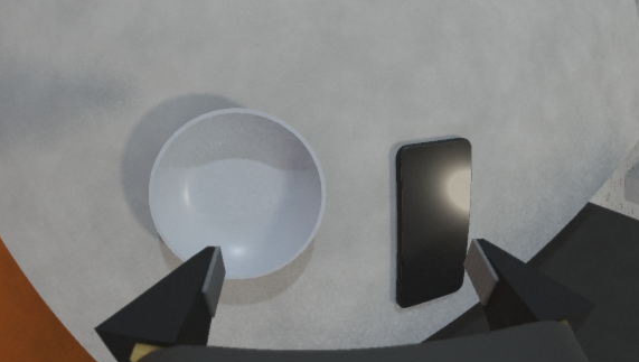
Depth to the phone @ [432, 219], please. 11.4 inches
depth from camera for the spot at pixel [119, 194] 9 inches
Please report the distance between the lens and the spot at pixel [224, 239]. 9.8 inches
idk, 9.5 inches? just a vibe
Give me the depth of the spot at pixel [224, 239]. 9.8 inches
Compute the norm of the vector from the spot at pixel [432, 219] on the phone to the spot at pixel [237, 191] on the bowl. 6.6 inches
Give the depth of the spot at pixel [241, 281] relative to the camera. 10.6 inches
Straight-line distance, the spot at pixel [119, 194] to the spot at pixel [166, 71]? 4 inches
